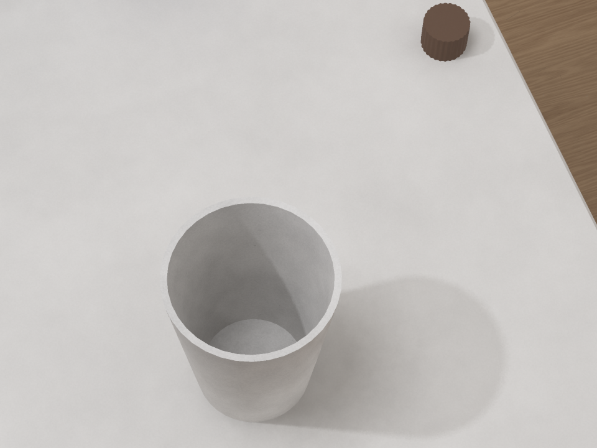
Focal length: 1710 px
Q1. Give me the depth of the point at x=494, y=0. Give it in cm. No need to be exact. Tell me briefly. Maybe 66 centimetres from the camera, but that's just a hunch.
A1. That's 170 centimetres.

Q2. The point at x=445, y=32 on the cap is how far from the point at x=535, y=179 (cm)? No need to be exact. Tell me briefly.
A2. 9 centimetres or so.

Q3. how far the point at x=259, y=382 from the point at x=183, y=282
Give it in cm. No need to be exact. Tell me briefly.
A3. Around 6 centimetres.

